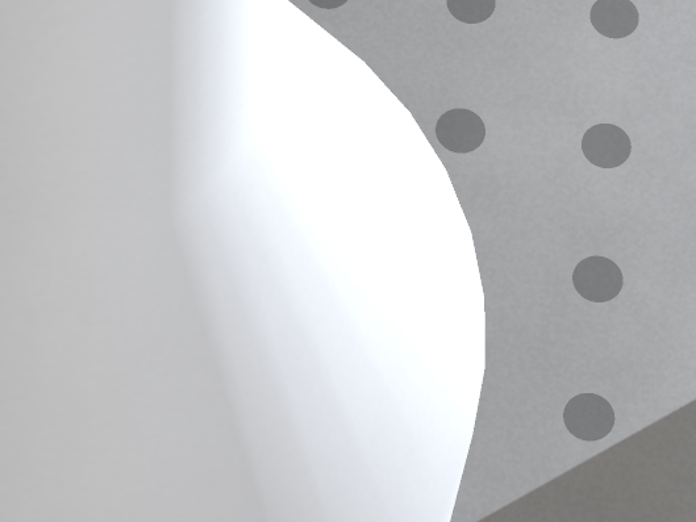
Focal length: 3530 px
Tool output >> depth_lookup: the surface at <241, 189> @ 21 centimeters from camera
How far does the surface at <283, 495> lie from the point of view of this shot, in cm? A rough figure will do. Around 23 centimeters.
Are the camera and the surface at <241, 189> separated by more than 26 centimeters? No.
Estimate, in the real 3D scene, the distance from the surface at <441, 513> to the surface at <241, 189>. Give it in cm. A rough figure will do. Around 4 centimeters.
